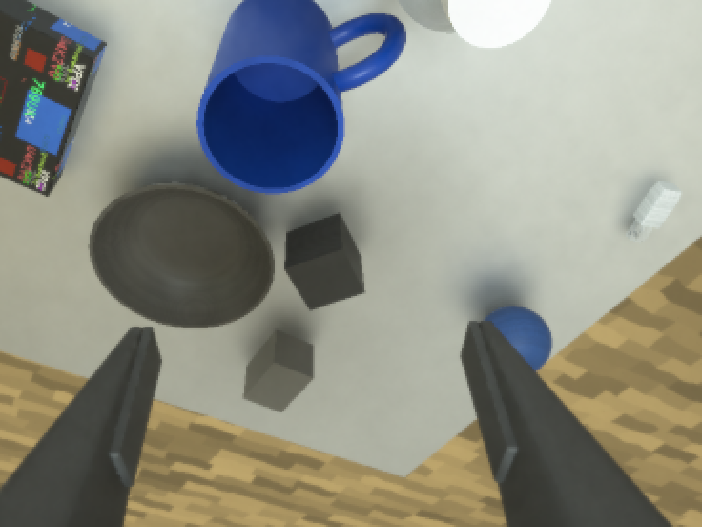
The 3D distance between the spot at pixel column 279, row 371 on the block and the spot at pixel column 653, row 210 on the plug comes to 12 inches.
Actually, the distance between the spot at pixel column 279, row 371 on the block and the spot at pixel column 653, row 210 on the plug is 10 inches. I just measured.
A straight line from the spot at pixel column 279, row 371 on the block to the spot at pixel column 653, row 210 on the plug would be 10 inches long.
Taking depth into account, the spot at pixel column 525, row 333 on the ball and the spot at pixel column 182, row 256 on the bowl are 9 inches apart.
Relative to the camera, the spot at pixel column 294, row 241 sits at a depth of 14 inches.
